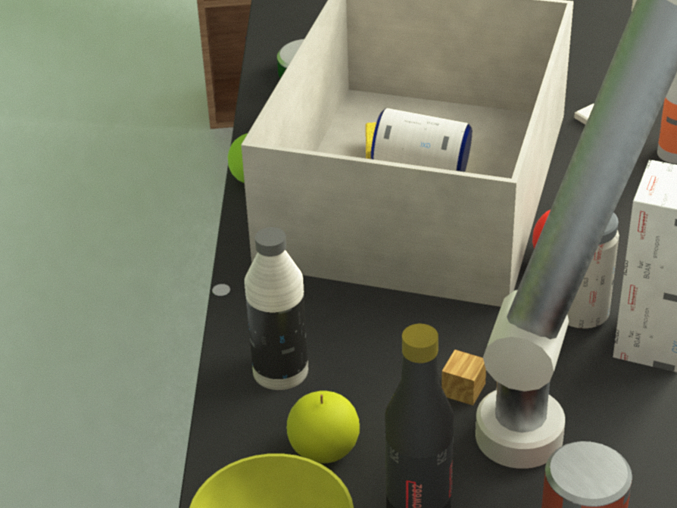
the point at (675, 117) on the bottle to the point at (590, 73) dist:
23.8cm
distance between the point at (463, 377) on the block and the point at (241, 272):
32.6cm
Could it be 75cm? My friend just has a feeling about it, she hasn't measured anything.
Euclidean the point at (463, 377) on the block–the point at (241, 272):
32.6cm
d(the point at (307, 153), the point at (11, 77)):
215.3cm
